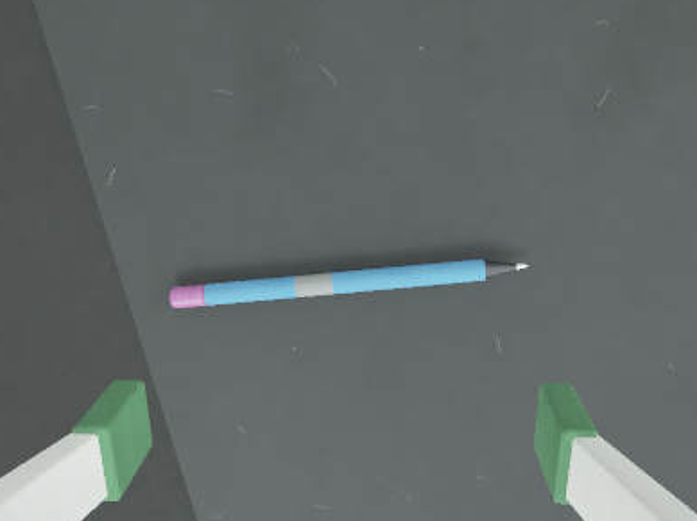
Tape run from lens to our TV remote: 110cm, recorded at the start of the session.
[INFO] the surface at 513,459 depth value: 22.9cm
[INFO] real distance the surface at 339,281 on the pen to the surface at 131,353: 8.6cm
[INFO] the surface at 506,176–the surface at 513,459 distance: 11.6cm
